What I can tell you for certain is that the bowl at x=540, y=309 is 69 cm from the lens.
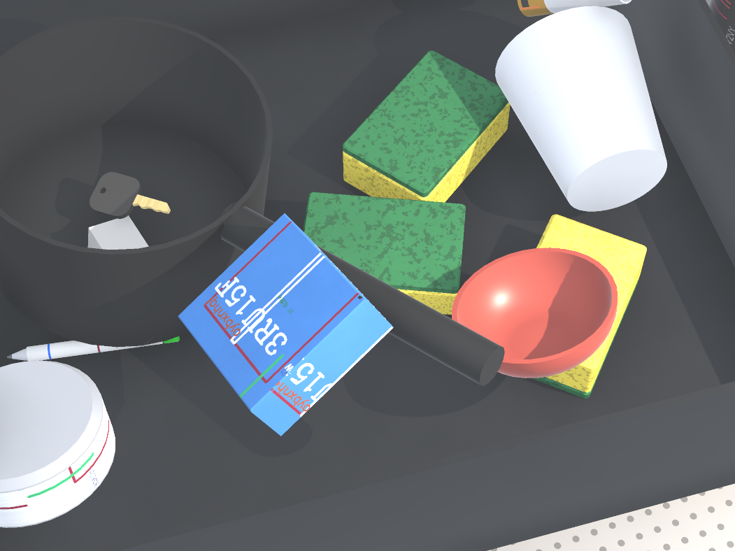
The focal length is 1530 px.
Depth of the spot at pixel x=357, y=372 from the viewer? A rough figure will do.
That's 71 cm.
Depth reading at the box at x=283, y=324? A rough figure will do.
The depth is 60 cm.
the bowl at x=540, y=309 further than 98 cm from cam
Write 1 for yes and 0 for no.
0
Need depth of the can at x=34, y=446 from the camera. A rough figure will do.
The depth is 59 cm.
